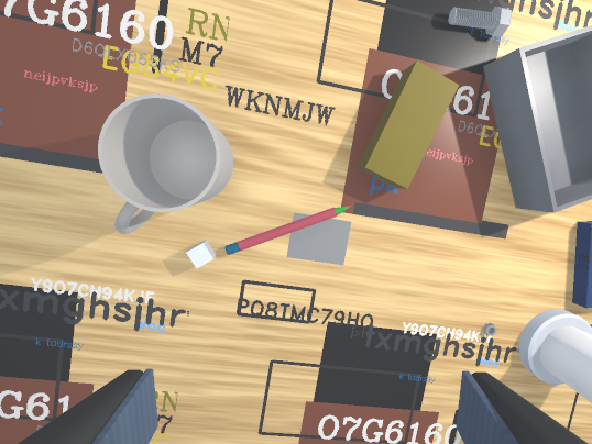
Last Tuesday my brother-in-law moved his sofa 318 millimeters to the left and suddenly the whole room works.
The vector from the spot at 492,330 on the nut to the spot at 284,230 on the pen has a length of 279 millimeters.
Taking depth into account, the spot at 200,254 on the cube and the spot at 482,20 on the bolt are 373 millimeters apart.
